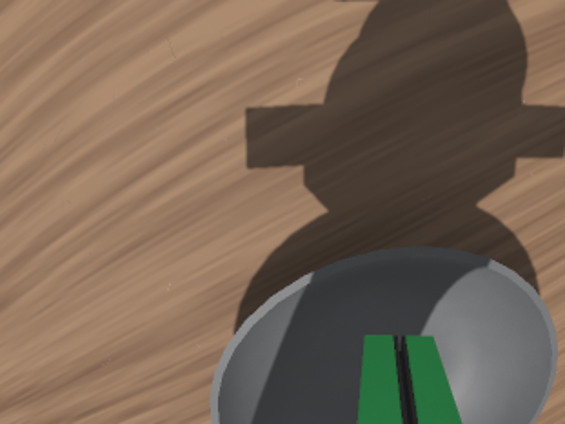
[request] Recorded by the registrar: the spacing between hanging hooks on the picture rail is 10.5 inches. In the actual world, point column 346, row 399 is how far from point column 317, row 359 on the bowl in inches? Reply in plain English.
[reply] In the real scene, point column 317, row 359 on the bowl and point column 346, row 399 are separated by 1.1 inches, point to point.
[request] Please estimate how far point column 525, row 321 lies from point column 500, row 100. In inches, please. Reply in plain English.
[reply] The straight-line distance between point column 525, row 321 and point column 500, row 100 is 3.5 inches.
